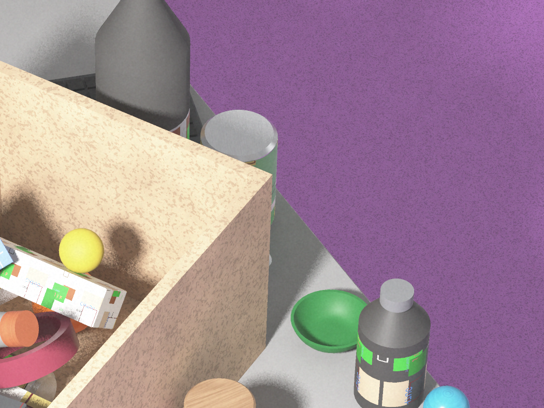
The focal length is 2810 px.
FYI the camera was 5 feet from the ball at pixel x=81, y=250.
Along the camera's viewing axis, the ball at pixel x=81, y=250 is 5 feet out.
